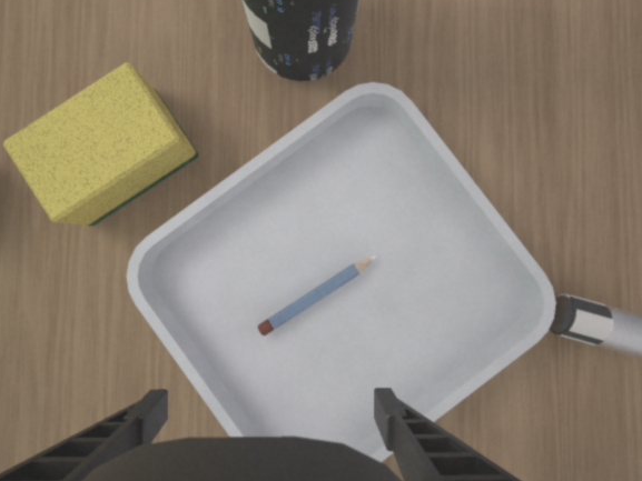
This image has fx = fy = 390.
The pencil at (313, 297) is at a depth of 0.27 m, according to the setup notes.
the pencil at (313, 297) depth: 0.27 m
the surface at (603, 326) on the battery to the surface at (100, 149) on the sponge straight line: 0.34 m
